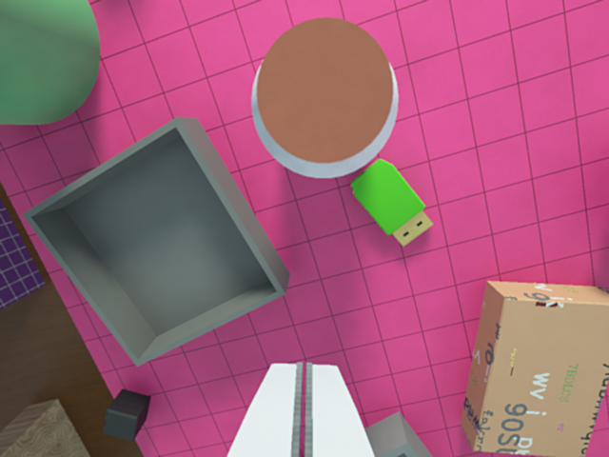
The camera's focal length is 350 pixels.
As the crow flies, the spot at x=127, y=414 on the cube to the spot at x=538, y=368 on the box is 9.6 inches.
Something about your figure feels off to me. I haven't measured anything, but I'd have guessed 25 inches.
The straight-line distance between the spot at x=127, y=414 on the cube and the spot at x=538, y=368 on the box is 9.6 inches.
